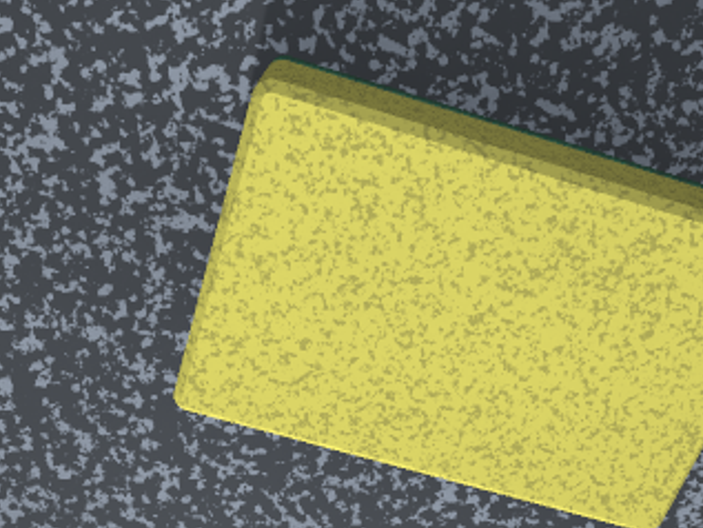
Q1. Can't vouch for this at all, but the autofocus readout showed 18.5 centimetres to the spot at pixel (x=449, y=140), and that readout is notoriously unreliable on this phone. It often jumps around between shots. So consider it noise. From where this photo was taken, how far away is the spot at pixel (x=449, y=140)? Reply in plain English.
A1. Maybe 15 centimetres.

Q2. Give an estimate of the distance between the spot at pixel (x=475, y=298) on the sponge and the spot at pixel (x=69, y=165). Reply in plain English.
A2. Somewhere around 9.5 centimetres.

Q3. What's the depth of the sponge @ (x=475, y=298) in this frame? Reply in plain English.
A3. Approximately 16 centimetres.

